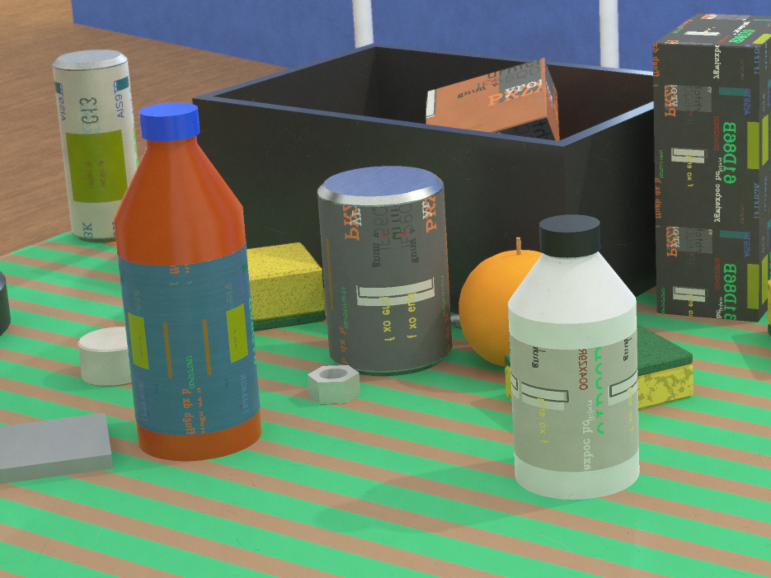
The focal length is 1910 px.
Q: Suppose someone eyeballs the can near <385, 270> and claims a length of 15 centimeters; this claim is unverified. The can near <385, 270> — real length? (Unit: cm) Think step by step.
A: Depth: about 112.8 cm
Endpoints: (379, 167), (390, 375)
Size in the image = sqrt((390 - 379)^2 + (375 - 167)^2) = 208 px
Real size = depth * size in the image / focal length = 112.8 * 208 / 1910 = 12.3 cm
